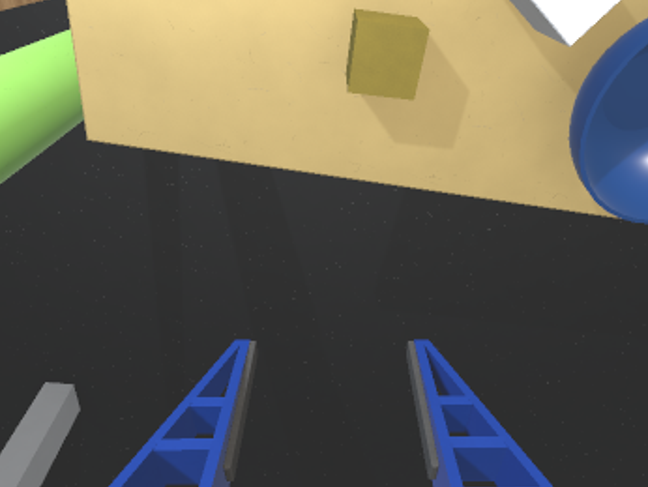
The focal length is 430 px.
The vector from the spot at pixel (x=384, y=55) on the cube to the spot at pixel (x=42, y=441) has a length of 201.4cm.
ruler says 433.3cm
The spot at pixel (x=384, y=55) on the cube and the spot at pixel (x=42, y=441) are 433.3cm apart.
